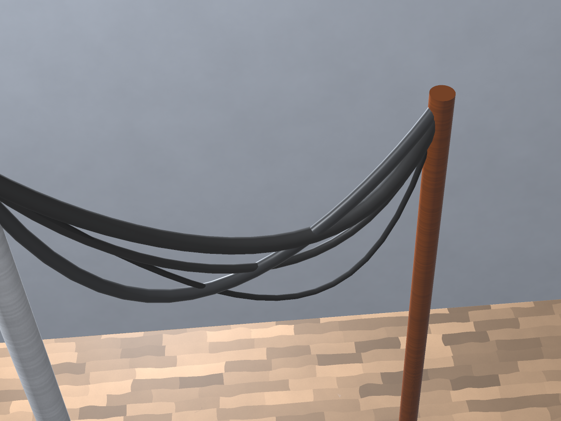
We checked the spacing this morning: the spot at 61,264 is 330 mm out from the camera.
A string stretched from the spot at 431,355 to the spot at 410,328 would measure 209 mm.
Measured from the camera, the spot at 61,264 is 330 mm away.
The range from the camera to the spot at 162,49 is 772 mm.
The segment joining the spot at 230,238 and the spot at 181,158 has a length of 510 mm.
